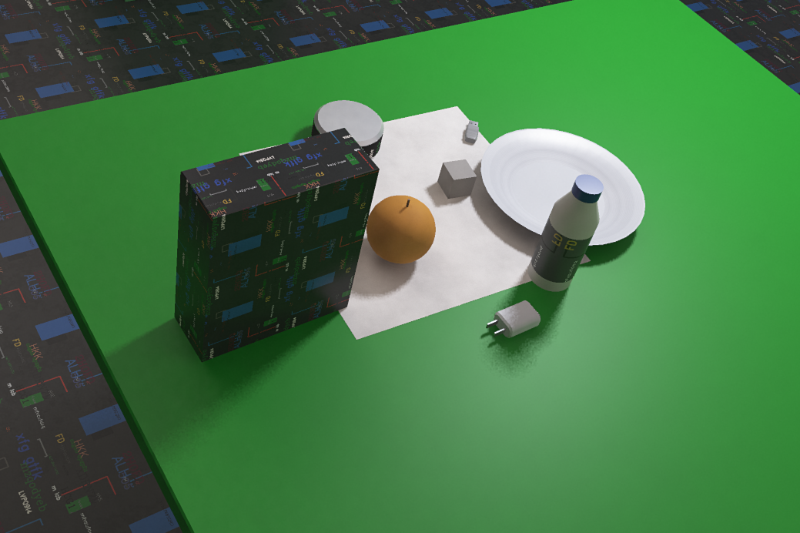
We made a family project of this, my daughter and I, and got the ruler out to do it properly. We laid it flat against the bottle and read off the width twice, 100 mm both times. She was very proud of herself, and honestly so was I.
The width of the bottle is 100 mm.
